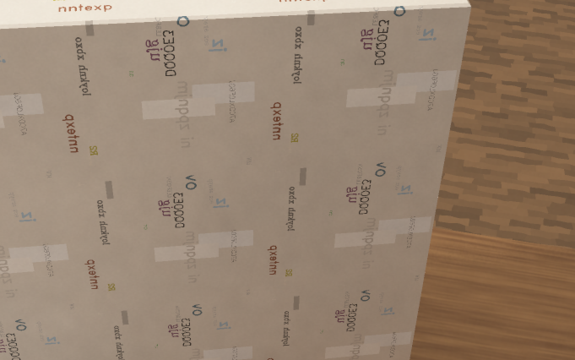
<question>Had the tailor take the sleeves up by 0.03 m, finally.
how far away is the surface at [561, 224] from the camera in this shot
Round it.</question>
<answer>The depth at the surface at [561, 224] is 1.83 m.</answer>
